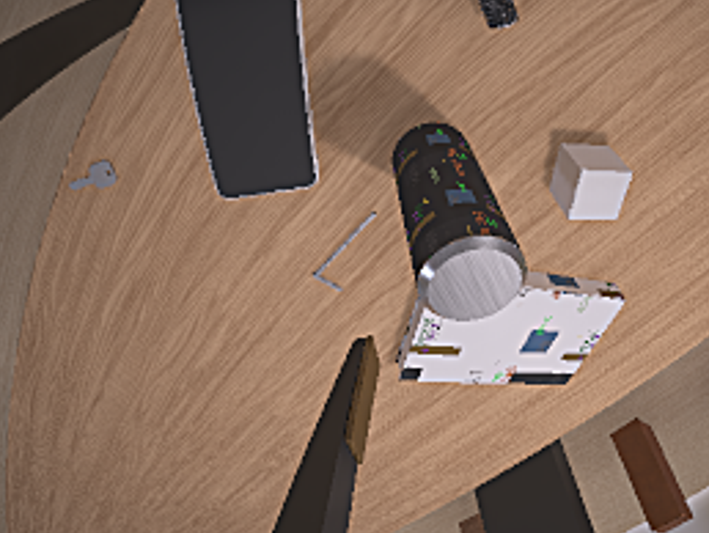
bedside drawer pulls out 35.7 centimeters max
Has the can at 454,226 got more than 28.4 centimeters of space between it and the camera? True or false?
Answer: False.
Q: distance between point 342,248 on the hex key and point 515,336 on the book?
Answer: Approx. 17.5 centimeters.
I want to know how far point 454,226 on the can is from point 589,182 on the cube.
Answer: Approx. 13.8 centimeters.
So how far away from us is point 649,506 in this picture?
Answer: Approx. 176.9 centimeters.
